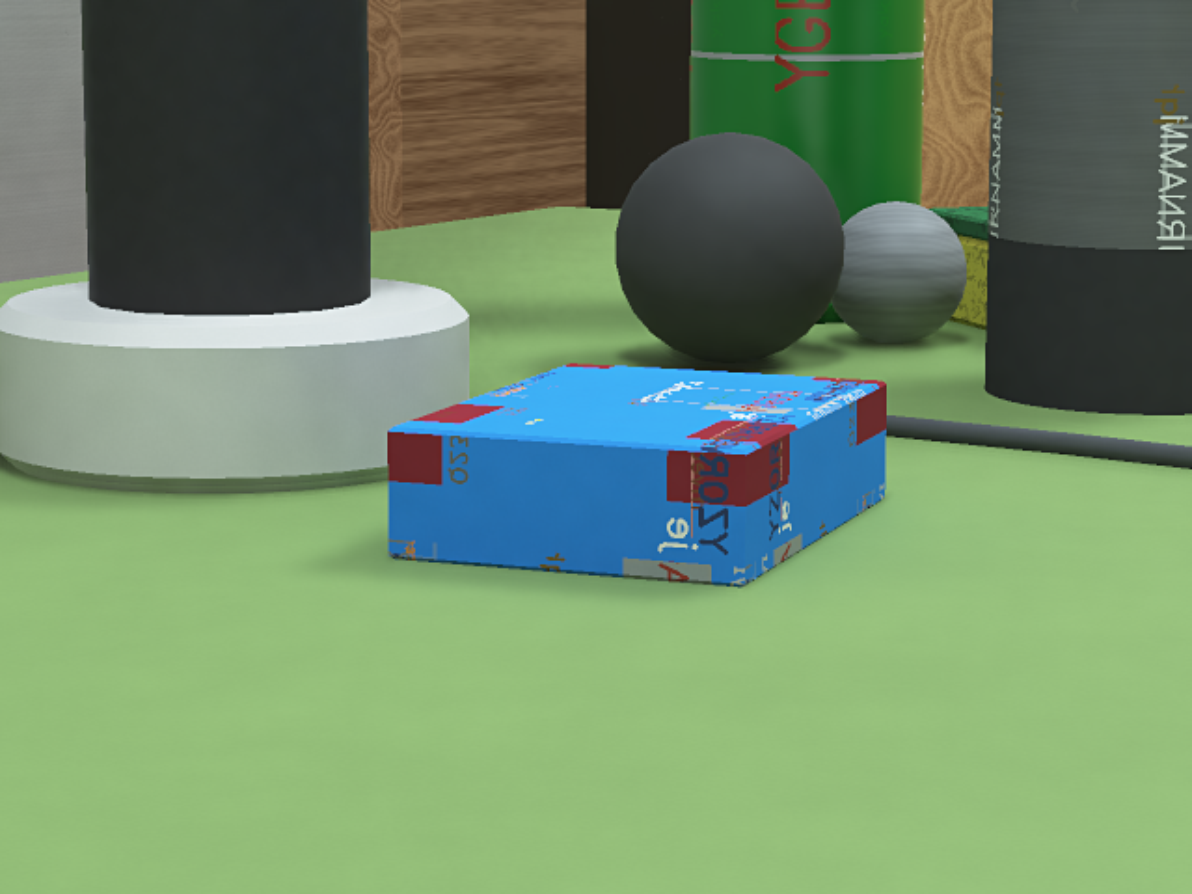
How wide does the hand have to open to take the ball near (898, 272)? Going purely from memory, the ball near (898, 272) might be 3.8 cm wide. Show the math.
Distance from the camera ≈ 86.2 cm
Endpoints: (844, 265), (966, 283)
Size in the image = √((966 - 844)² + (283 - 265)²) = 123 px
Focal length ≈ 3110 px
True size = distance from the camera × size in the image / focal length = 86.2 × 123 / 3110 = 3.4 cm
